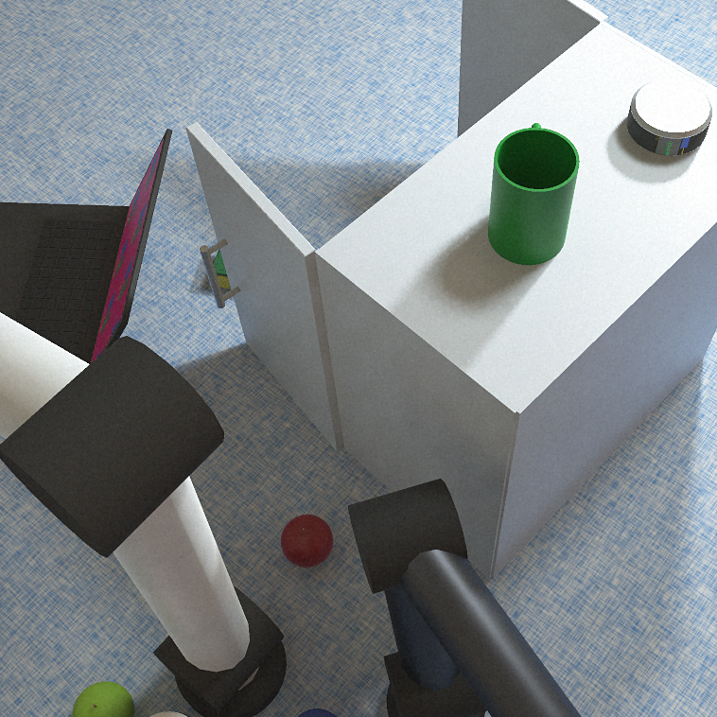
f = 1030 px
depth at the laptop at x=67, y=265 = 1593 mm.
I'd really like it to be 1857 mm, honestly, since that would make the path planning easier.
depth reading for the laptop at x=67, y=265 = 1593 mm.
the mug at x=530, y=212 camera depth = 942 mm.
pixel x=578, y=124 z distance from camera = 1104 mm.
